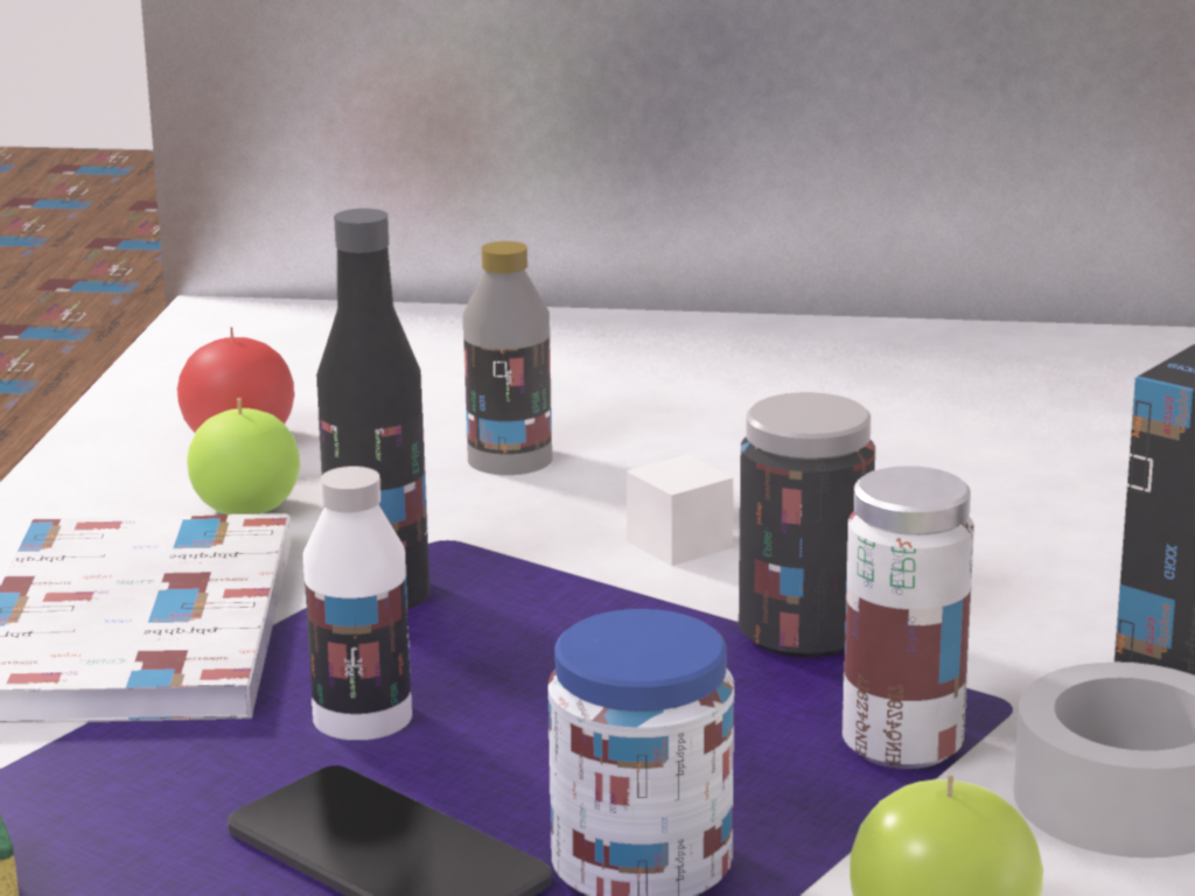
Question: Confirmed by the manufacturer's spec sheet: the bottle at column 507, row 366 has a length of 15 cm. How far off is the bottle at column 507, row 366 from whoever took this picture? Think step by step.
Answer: Real size = 15.0 cm (from the question)
Edge pixels: (503, 242), (510, 474)
Apparent size = √((510 − 503)² + (474 − 242)²) = 232 px
Focal length ≈ 2420 px
Depth = focal length × real size ÷ apparent size = 2420 × 15.0 ÷ 232 = 156.5 cm
